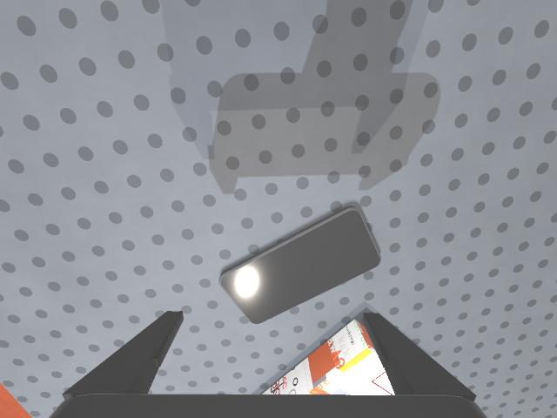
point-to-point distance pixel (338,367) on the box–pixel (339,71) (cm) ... 28
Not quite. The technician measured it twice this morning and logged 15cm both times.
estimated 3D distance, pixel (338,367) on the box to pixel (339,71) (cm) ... 15
